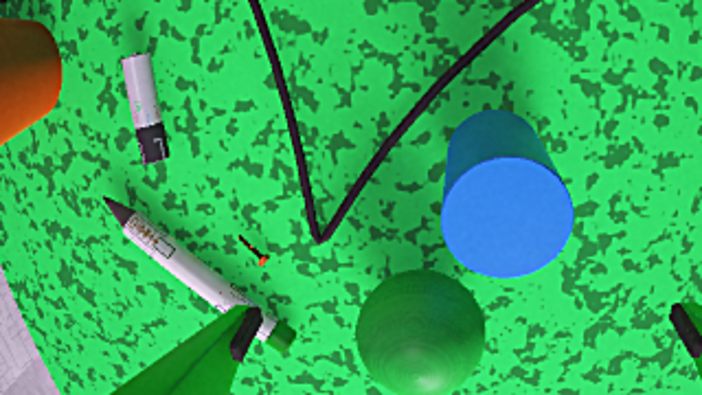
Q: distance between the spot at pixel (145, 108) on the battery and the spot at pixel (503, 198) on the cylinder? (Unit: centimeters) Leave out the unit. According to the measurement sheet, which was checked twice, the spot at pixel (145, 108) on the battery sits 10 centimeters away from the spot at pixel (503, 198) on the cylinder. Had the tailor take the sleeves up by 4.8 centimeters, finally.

10

